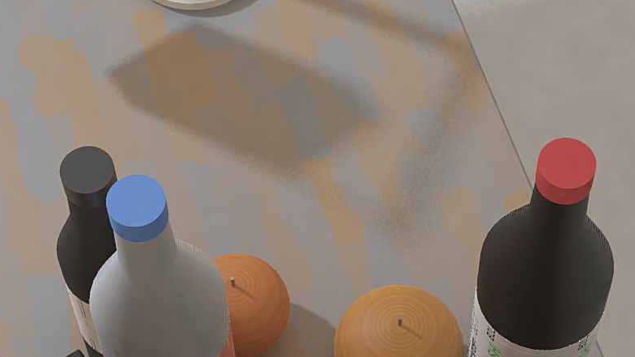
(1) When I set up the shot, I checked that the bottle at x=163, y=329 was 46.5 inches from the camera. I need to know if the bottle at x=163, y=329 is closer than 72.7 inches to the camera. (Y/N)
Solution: Y
